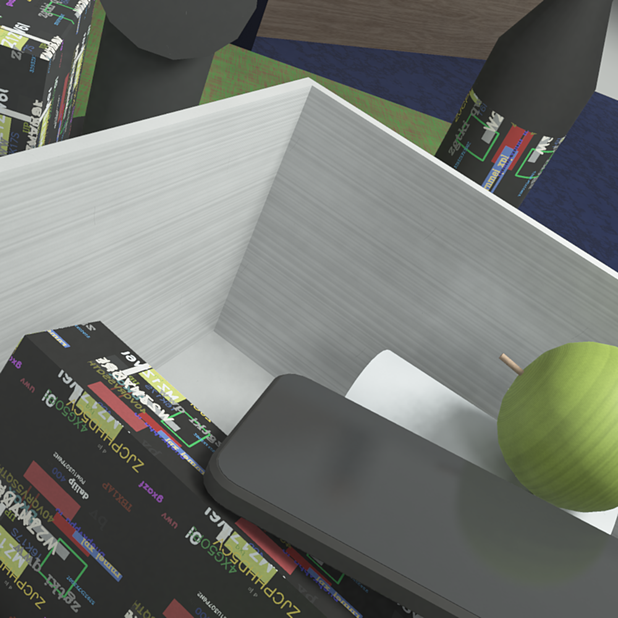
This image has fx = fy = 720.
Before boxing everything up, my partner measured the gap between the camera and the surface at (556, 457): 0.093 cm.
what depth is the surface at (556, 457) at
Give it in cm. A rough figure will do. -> I think there's been a mix-up: it looks like 24 cm, not 0.093 cm.
